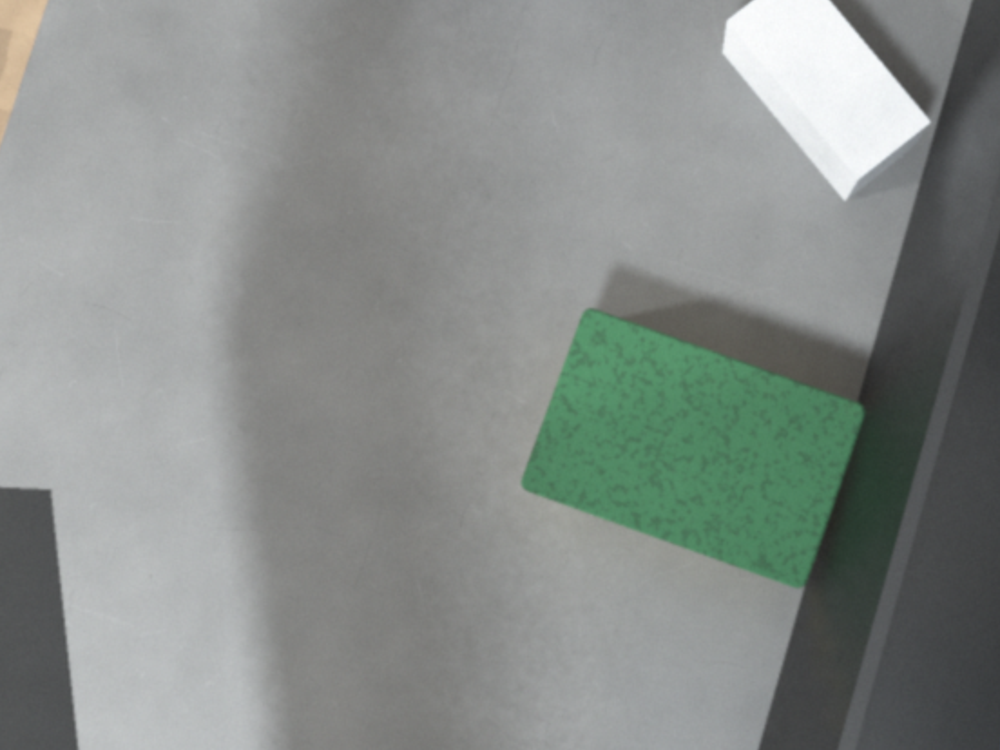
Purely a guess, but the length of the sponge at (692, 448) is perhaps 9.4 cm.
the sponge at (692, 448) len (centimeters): 11.2
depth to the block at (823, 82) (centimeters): 50.7
